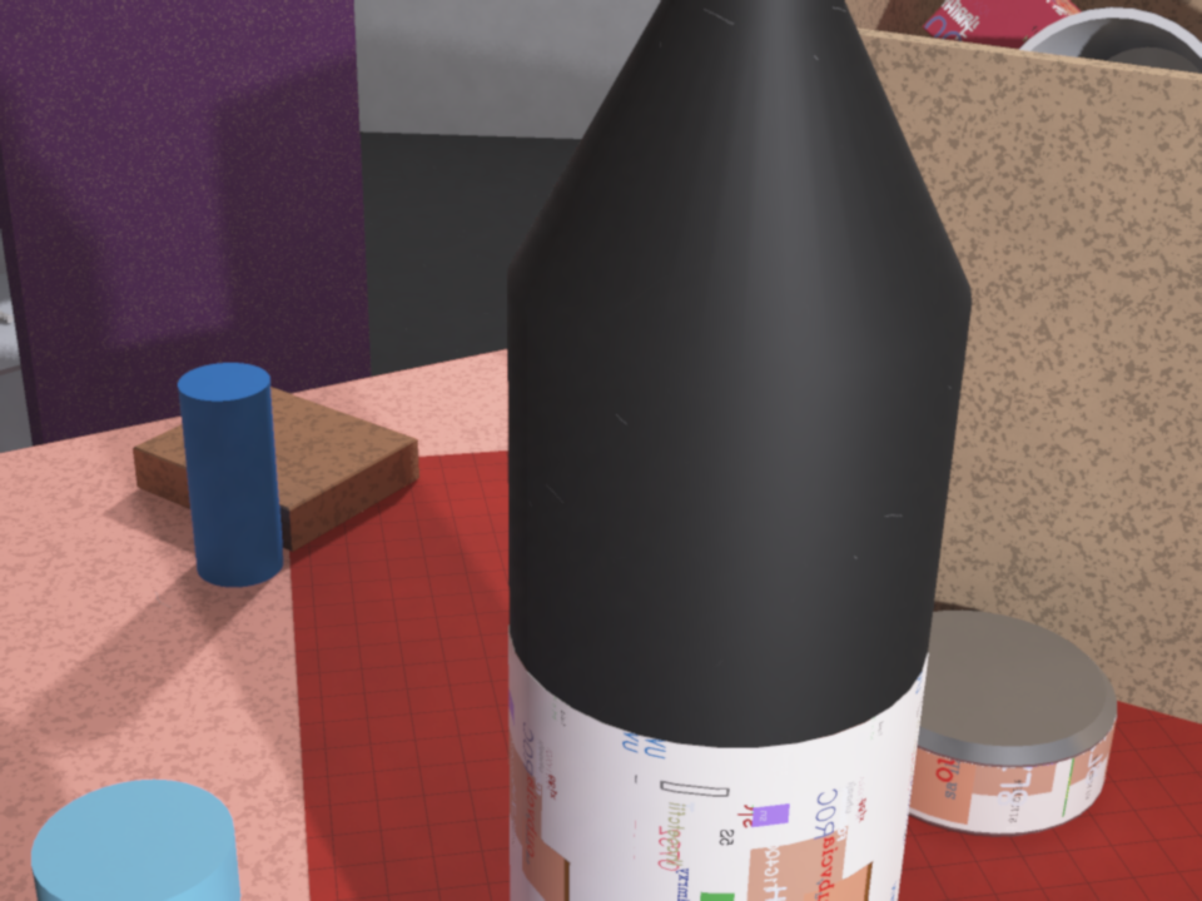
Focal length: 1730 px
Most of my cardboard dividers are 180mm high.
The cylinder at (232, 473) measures 32mm across.
